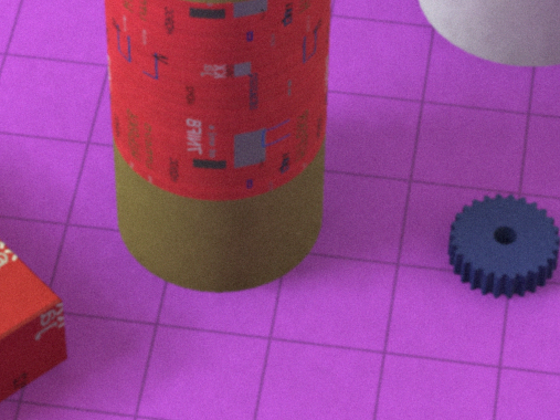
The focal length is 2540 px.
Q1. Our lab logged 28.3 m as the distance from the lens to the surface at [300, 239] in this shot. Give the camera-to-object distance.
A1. That 28.3 m doesn't fit this picture. I'd estimate 28.3 inches.

